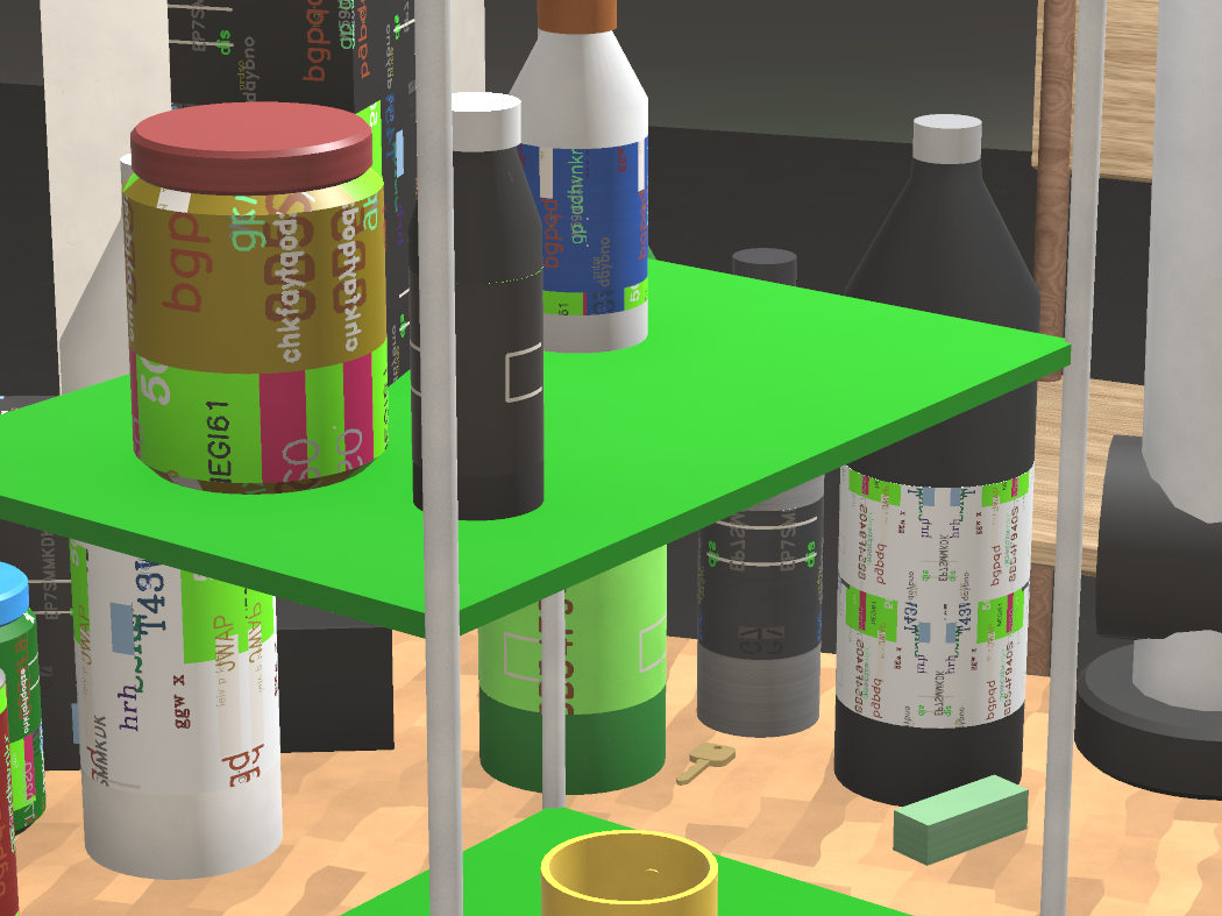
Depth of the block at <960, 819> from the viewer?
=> 152.3 centimetres.
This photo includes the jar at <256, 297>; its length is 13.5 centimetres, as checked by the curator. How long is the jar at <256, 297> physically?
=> 13.5 centimetres.
